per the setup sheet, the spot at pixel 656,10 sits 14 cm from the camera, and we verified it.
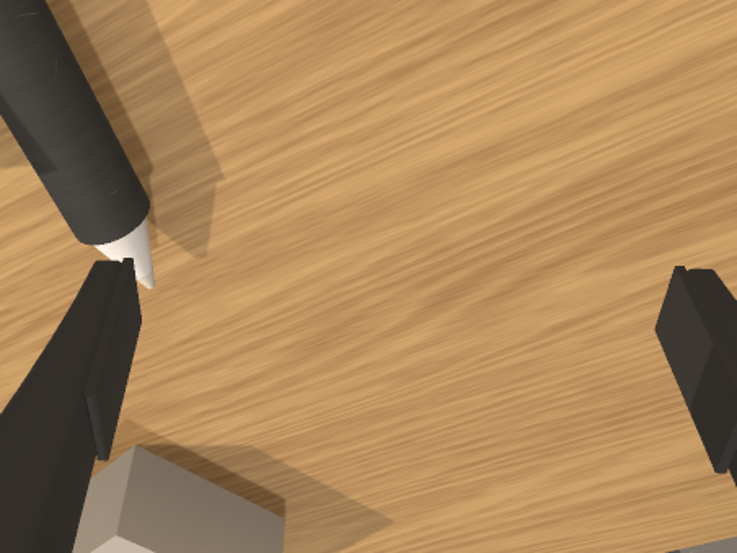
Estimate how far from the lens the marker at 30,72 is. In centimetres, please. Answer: 12.9
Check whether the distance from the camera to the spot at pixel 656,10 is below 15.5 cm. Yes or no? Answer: yes
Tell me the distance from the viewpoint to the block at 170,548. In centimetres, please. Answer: 21.2
